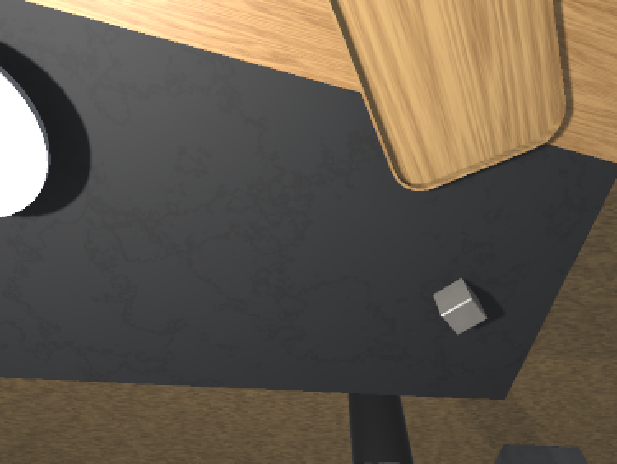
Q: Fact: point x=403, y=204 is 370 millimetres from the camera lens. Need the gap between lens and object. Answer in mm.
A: 370 millimetres
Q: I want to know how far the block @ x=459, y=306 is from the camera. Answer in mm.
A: roughly 385 millimetres
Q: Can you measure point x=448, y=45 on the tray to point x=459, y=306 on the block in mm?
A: roughly 228 millimetres
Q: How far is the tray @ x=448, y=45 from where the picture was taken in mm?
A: roughly 300 millimetres
